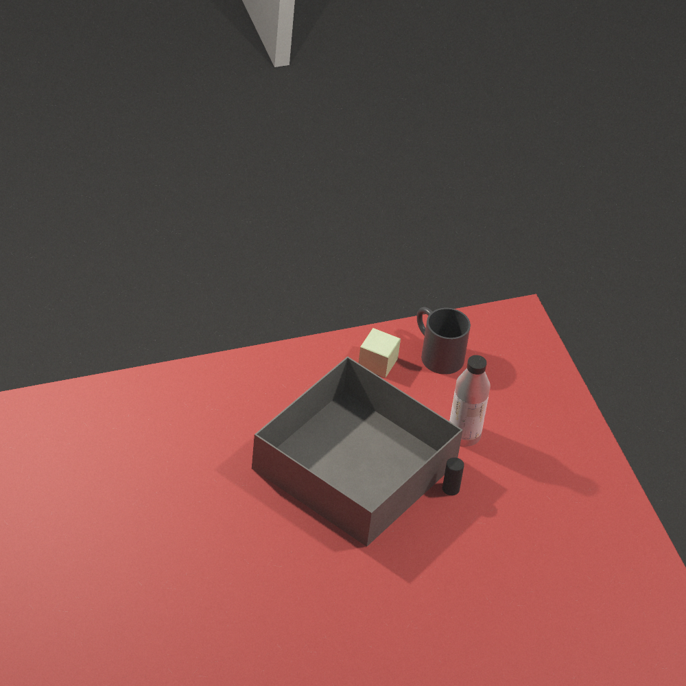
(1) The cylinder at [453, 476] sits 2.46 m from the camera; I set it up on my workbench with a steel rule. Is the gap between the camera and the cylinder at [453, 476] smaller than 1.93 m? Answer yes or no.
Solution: no
